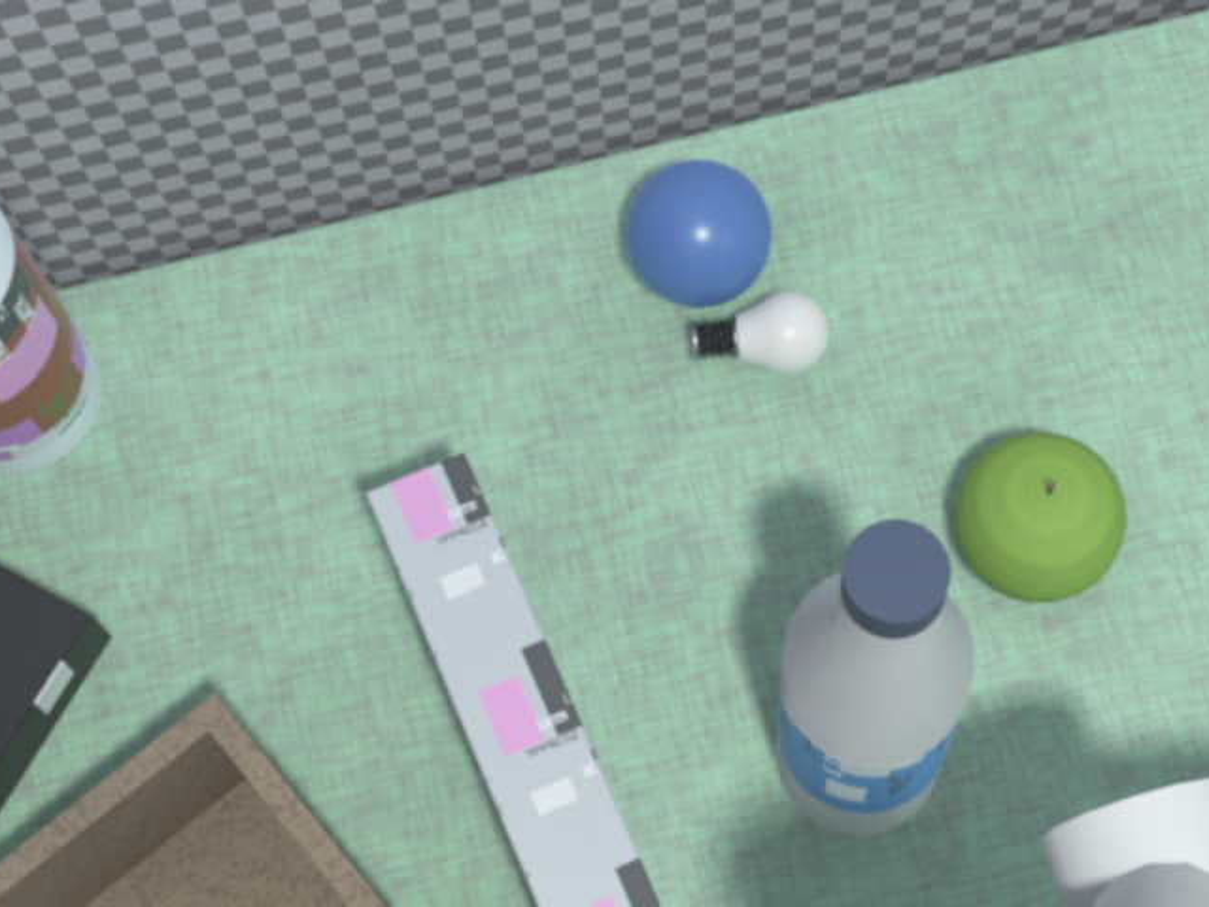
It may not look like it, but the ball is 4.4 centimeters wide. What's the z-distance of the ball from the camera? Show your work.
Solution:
True span = 4.4 cm (your figure)
Edge pixels: (626, 233), (771, 233)
Span in the image = 771 - 626 = 145 px
Focal length: about 2420 px
Depth = focal length * true span / span in the image = 2420 * 4.4 / 145 = 73.4 cm
